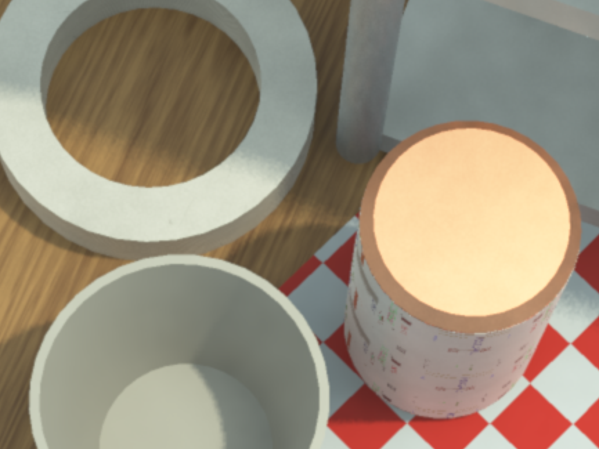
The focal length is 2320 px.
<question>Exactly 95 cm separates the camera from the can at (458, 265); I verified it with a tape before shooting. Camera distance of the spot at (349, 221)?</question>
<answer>113.4 cm</answer>
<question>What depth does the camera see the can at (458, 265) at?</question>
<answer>95 cm</answer>
